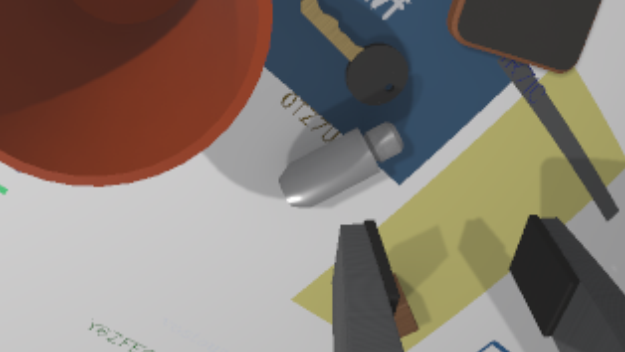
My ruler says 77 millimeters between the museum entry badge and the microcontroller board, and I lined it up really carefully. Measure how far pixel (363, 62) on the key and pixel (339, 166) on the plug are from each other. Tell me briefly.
I get 43 millimeters.
